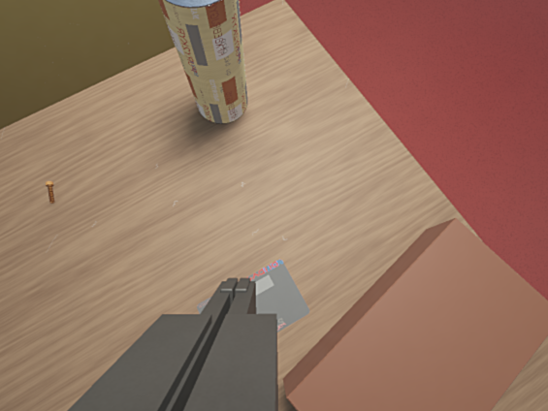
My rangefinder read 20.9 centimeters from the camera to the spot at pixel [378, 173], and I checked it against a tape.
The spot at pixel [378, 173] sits 20.9 centimeters from the camera.
